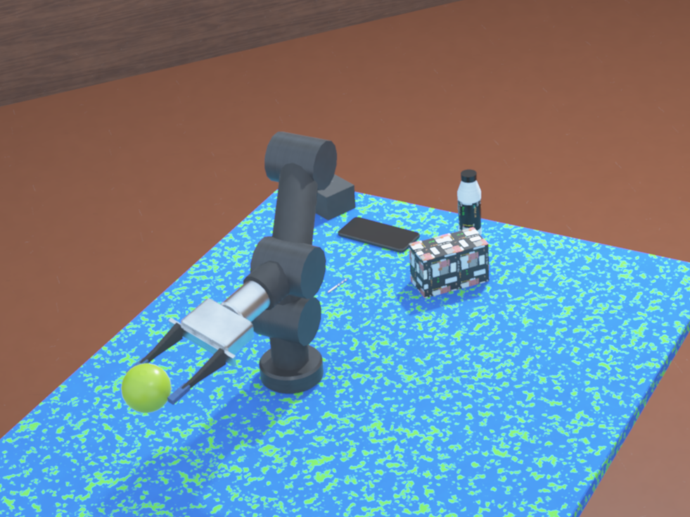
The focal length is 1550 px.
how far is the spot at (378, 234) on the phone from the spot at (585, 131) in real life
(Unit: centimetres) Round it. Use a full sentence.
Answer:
A straight line from the spot at (378, 234) on the phone to the spot at (585, 131) would be 189 centimetres long.
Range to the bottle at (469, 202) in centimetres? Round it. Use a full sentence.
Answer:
The distance between the lens and the bottle at (469, 202) is 290 centimetres.
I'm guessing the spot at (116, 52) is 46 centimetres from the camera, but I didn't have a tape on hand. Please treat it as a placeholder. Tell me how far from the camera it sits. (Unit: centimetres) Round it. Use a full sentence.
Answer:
The depth at the spot at (116, 52) is 519 centimetres.
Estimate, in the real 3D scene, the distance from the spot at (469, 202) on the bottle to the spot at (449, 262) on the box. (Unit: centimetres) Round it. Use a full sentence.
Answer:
Measured point to point, the spot at (469, 202) on the bottle and the spot at (449, 262) on the box are 19 centimetres apart.
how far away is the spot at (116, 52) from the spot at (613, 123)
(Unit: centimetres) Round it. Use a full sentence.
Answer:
A straight line from the spot at (613, 123) to the spot at (116, 52) would be 167 centimetres long.
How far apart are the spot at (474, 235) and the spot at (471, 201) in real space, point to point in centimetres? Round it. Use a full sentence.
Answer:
The vector from the spot at (474, 235) to the spot at (471, 201) has a length of 12 centimetres.
